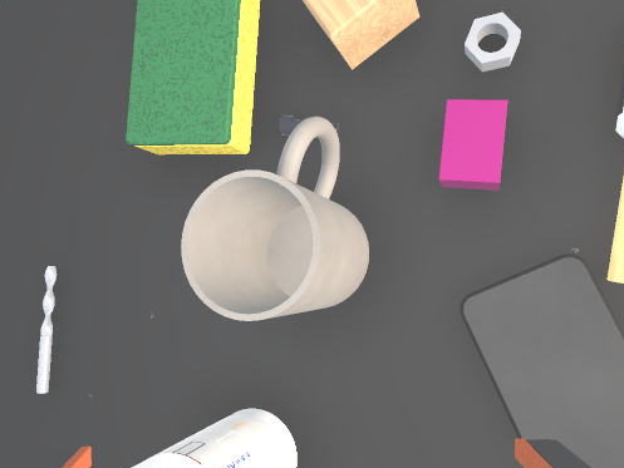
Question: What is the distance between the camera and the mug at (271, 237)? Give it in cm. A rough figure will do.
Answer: Its depth is about 34 centimetres.

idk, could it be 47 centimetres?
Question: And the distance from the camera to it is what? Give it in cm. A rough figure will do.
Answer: Depth: 34 centimetres.

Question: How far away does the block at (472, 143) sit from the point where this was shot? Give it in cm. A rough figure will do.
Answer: I'd say 28 centimetres.

